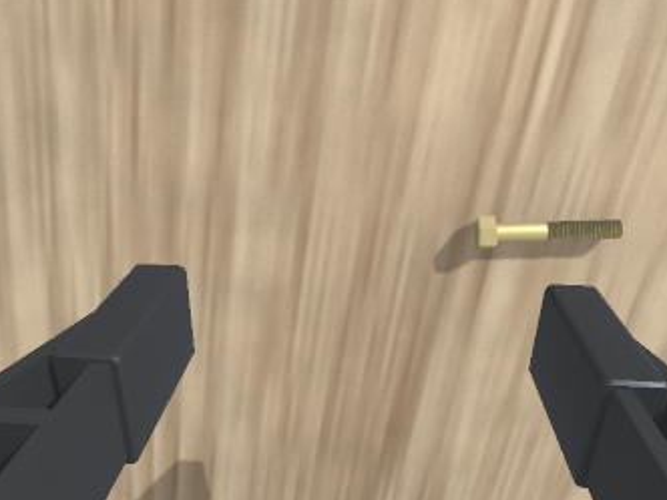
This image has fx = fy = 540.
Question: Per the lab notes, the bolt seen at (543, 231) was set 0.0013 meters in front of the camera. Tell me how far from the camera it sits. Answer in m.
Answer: Roughly 0.162 meters. The 0.0013 meters figure must have the wrong number or unit.

